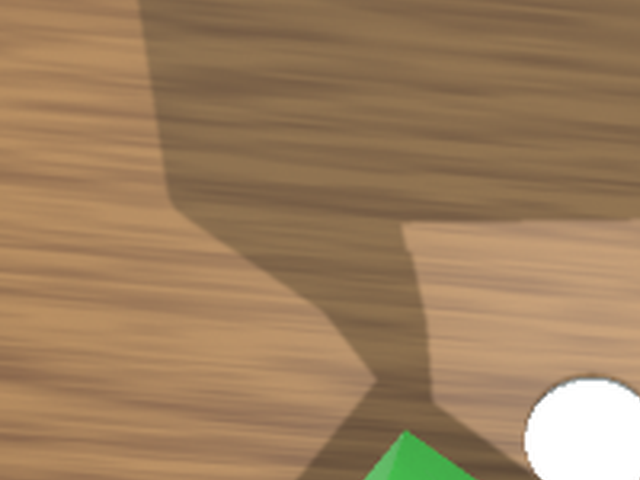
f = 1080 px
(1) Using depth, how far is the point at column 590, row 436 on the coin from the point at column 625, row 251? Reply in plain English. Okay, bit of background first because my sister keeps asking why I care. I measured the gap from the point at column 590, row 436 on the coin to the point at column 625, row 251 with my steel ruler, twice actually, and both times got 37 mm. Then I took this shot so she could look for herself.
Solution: Straight-line distance, the point at column 590, row 436 on the coin to the point at column 625, row 251: 37 mm.
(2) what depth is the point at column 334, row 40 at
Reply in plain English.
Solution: The depth at the point at column 334, row 40 is 194 mm.
